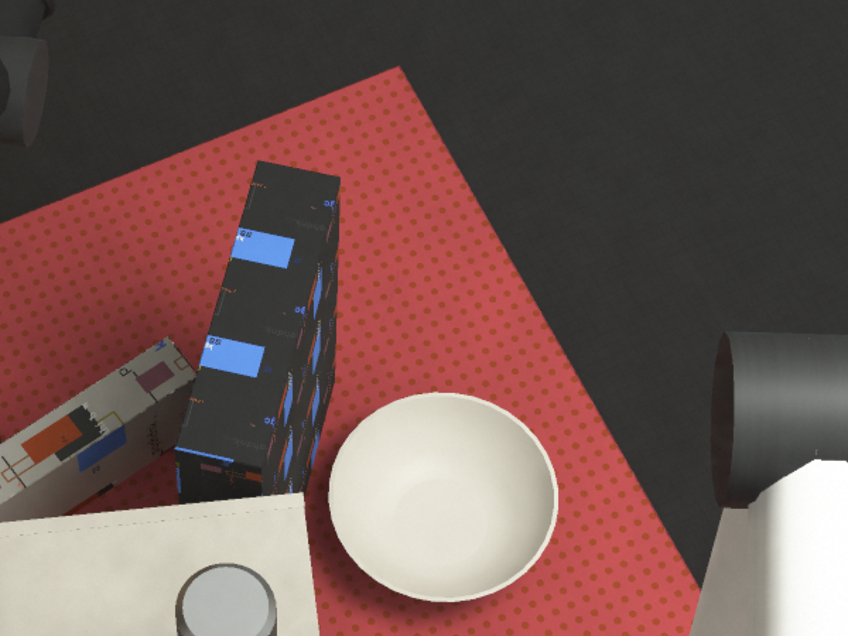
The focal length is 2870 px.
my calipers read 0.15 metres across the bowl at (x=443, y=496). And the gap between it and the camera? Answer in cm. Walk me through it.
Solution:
Actual size = 15.0 cm (from the question)
Edges: (330, 497), (557, 497)
Apparent size = 557 - 330 = 227 px
Distance from the camera = focal length * actual size / apparent size = 2870 * 15.0 / 227 = 189.6 cm
